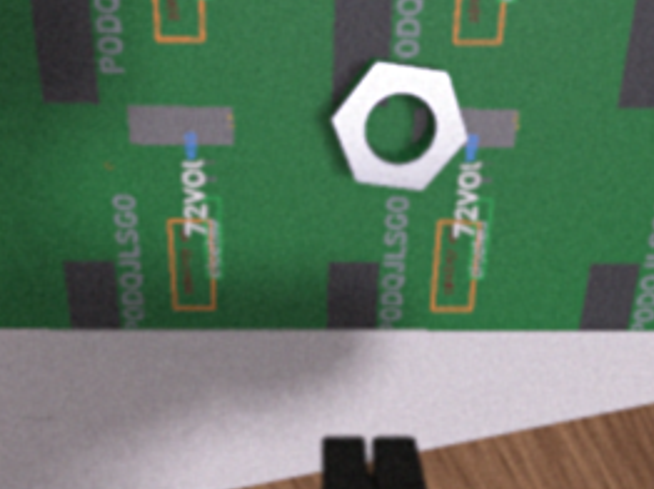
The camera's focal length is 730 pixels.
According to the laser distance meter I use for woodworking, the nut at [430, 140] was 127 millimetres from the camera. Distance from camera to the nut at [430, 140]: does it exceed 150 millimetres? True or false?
False
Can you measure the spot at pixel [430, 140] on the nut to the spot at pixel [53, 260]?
75 millimetres
